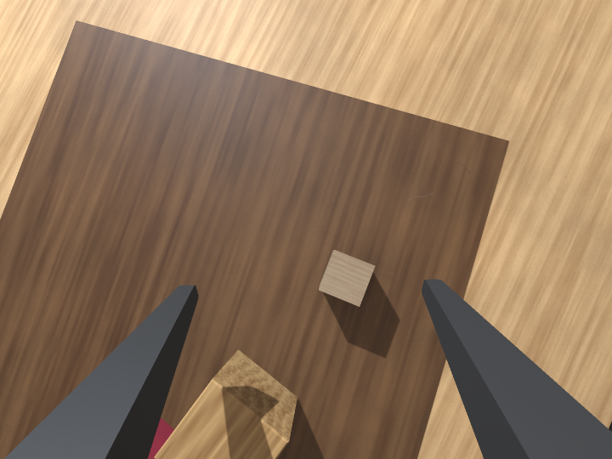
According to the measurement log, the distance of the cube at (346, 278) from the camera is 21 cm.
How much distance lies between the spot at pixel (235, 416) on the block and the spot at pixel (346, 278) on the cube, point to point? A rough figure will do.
11 cm
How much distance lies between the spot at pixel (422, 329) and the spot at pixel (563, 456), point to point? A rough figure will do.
15 cm
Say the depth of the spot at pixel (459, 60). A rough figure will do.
25 cm from the camera.
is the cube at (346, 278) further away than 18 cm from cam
yes
